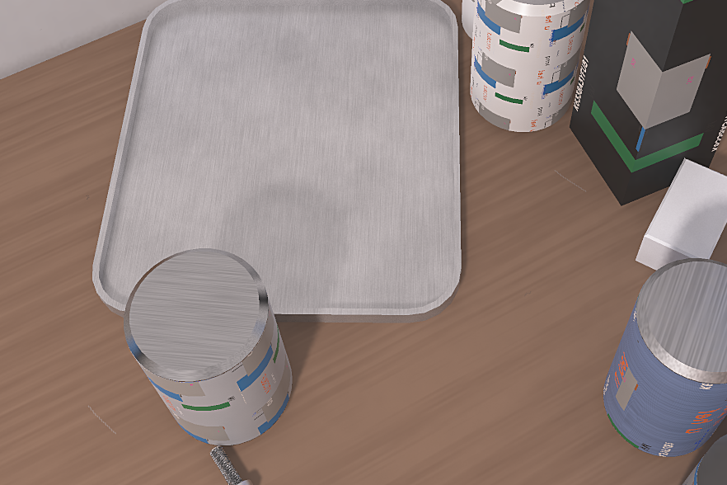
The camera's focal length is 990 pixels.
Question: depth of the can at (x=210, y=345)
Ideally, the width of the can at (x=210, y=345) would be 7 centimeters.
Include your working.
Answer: Physical size ≈ 7.1 cm
Edge pixels: (144, 370), (277, 325)
Size in pixels = √((277 − 144)² + (370 − 325)²) = 140 px
Depth = focal length × physical size ÷ size in pixels = 990 × 7.1 ÷ 140 = 50.2 cm
